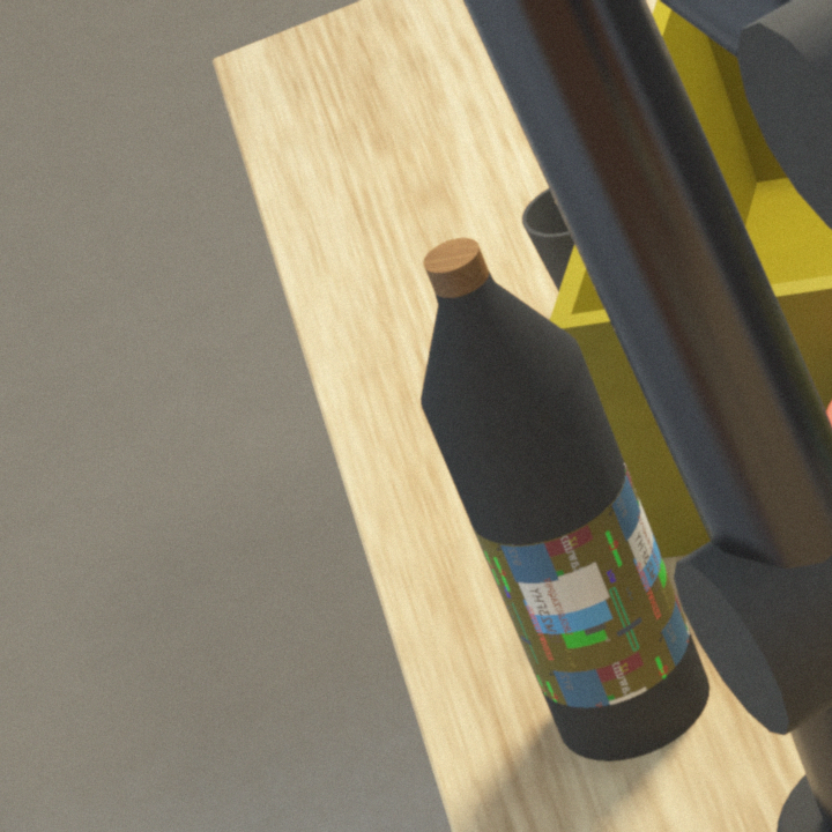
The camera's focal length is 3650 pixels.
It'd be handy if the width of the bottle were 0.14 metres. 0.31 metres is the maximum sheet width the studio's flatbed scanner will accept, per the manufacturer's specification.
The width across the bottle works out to 0.09 metres.
